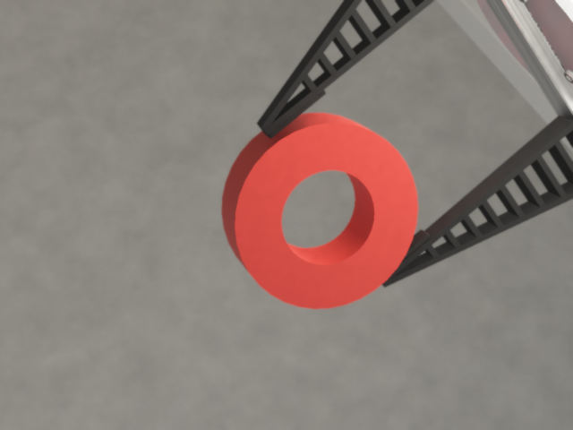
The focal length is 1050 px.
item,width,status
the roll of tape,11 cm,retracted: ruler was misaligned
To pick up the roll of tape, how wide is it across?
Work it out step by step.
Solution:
Distance: about 35.1 cm
Edge pixels: (250, 140), (388, 277)
Apparent span = sqrt((388 - 250)^2 + (277 - 140)^2) = 194 px
True span = distance * apparent span / focal length = 35.1 * 194 / 1050 = 6.5 cm
